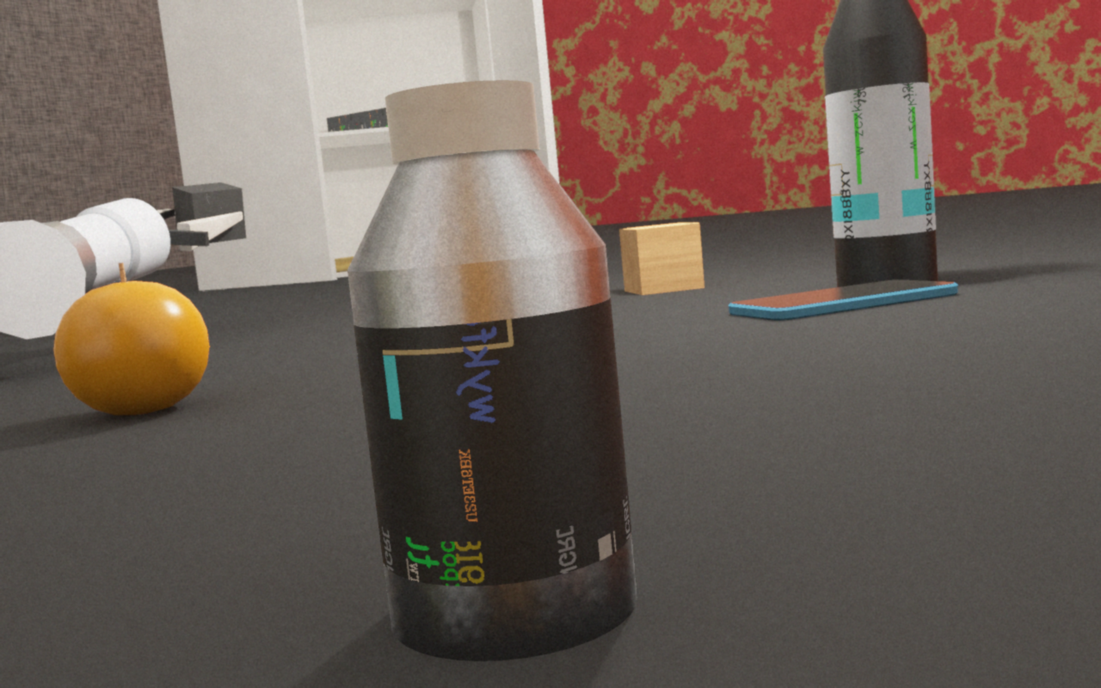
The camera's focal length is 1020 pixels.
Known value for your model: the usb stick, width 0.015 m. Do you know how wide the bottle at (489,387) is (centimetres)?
5 cm
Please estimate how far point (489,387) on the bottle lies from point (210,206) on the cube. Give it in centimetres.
88 cm
